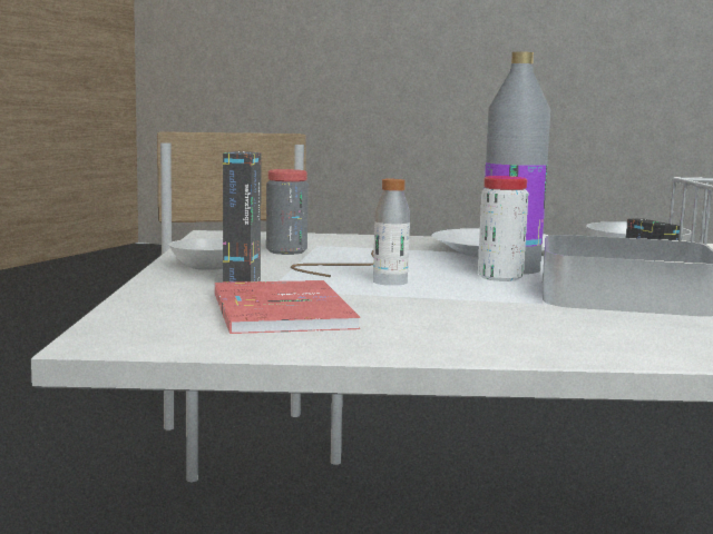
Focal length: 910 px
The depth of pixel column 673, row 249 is 1225 mm.
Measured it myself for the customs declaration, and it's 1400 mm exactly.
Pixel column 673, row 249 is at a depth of 1400 mm.
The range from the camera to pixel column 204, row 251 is 1404 mm.
